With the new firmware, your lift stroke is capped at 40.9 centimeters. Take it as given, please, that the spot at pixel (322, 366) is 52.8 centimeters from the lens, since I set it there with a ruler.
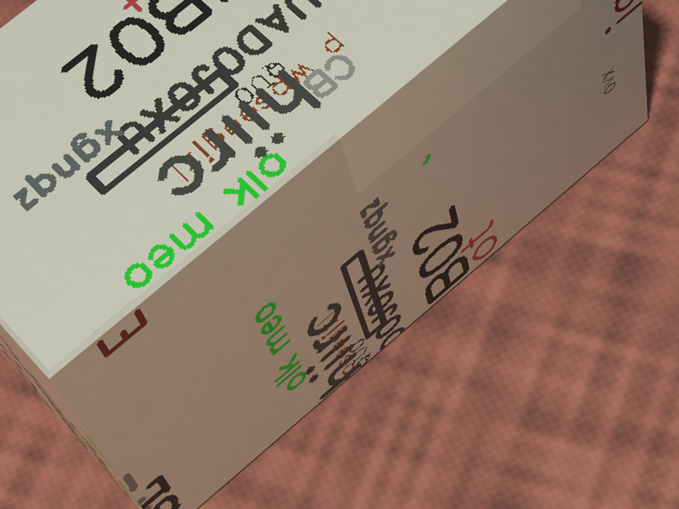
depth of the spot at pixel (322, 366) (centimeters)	52.8
